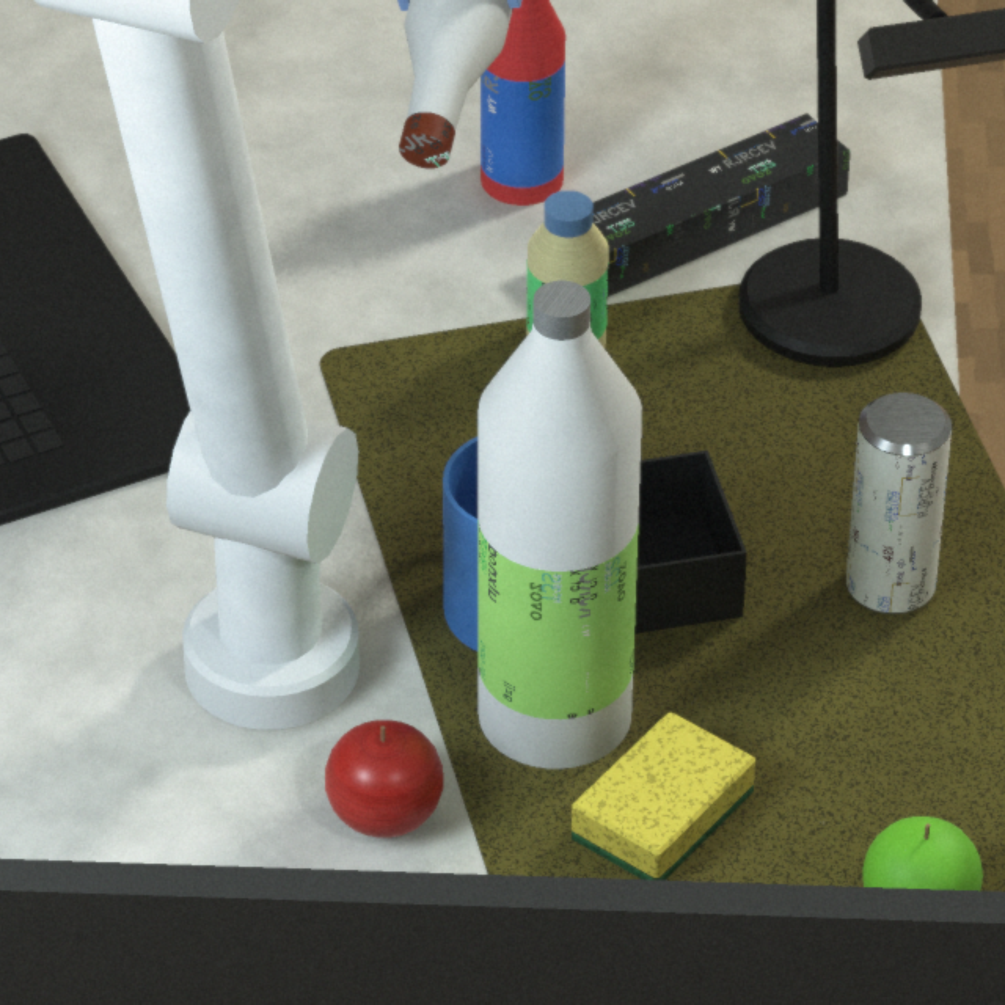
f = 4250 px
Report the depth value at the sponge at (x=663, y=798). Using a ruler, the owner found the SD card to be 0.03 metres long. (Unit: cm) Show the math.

Actual span ≈ 9.7 cm
Opposite edges: (604, 856), (721, 739)
Apparent span = √((721 - 604)² + (856 - 739)²) = 165 px
Distance = focal length × actual span / apparent span = 4250 × 9.7 / 165 = 249.8 cm
